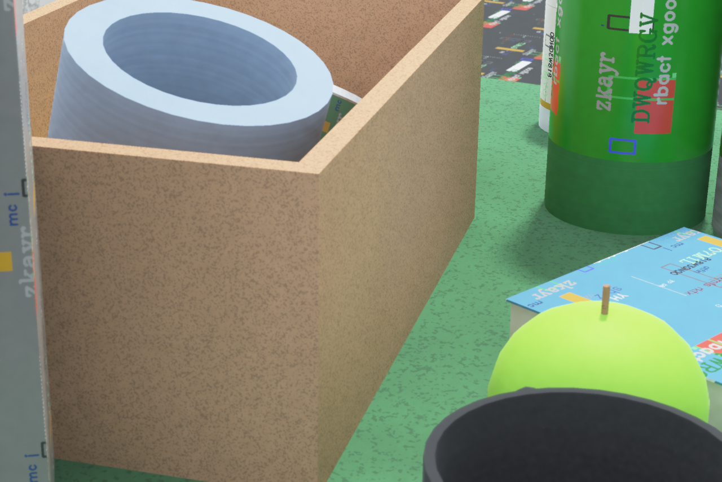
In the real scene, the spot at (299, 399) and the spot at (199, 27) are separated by 17.7 centimetres, point to point.
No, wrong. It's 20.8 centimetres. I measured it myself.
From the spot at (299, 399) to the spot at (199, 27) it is 20.8 centimetres.
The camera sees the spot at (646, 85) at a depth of 84.8 centimetres.
